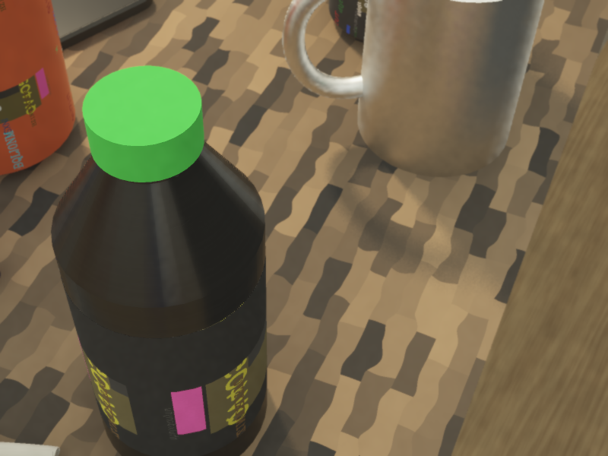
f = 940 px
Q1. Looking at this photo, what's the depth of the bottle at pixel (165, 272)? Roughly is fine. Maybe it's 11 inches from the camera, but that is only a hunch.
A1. 10 inches

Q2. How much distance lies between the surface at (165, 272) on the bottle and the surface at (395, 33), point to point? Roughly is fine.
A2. 7 inches

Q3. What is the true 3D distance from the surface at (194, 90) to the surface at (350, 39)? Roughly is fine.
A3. 10 inches

